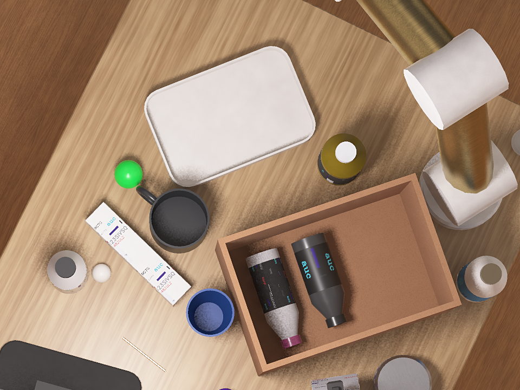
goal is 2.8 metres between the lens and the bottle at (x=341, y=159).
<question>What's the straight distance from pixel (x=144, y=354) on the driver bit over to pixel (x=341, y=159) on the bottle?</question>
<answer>Just about 0.42 metres.</answer>
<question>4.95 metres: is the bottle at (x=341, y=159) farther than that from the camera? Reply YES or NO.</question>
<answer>NO</answer>
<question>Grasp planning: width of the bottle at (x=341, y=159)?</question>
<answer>That'd be about 0.07 metres.</answer>
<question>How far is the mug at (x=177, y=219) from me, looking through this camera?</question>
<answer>The depth is 3.42 metres.</answer>
